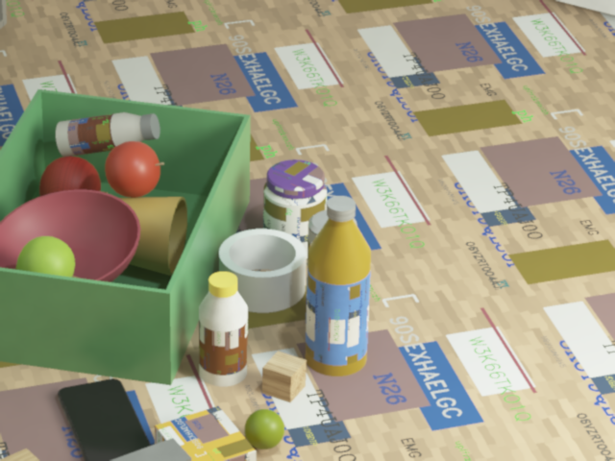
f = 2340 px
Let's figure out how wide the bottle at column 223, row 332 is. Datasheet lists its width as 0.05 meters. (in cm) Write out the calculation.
True size ≈ 5.0 cm (your figure)
No estimate is needed, so the answer is 5.0 cm.
